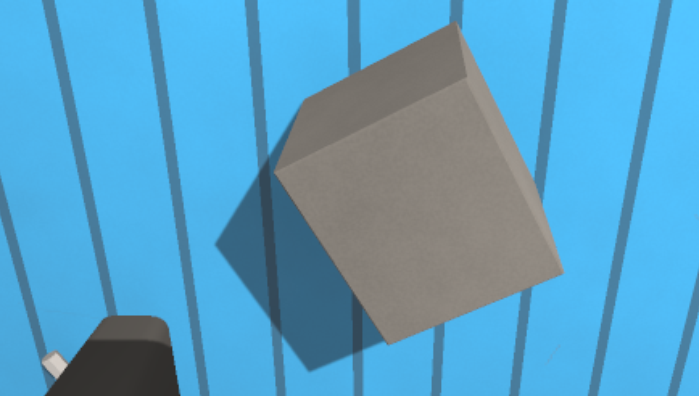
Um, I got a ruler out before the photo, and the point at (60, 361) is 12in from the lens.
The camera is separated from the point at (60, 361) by 12in.
